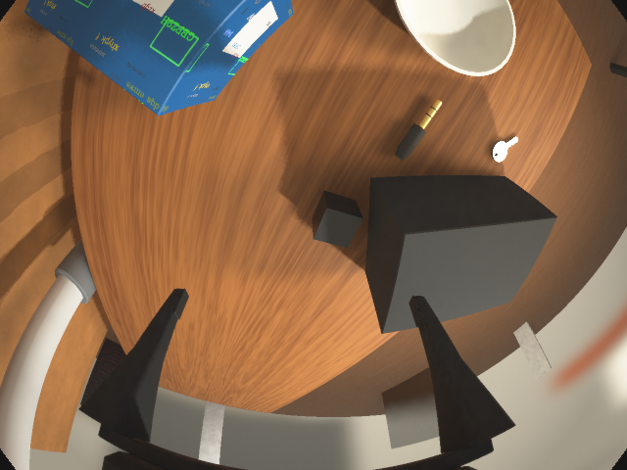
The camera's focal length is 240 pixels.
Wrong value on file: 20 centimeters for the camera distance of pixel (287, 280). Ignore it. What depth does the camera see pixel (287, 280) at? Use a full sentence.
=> The range from the camera to pixel (287, 280) is 26.8 centimeters.
